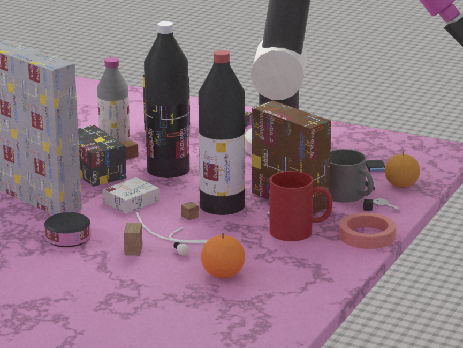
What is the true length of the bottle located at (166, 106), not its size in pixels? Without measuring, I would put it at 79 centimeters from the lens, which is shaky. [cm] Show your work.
Depth ~ 287.3 cm
Edge pixels: (165, 21), (168, 177)
Size in pixels = sqrt((168 - 165)**2 + (177 - 21)**2) = 156 px
Focal length ~ 1450 px
True size = depth * size in pixels / focal length = 287.3 * 156 / 1450 = 30.9 cm
